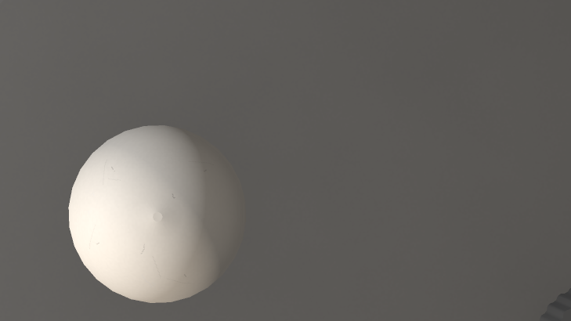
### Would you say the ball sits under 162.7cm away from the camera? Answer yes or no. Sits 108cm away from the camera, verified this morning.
Yes.

